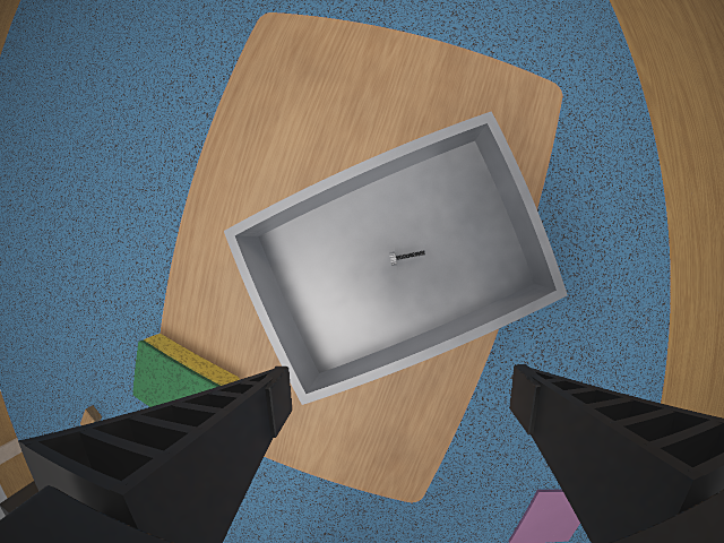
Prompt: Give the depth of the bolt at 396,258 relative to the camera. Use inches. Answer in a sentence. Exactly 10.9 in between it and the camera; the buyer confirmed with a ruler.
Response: No need to estimate: it's 10.9 in.

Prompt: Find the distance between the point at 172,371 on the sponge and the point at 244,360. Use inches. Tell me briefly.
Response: Straight line: 2.9 in.

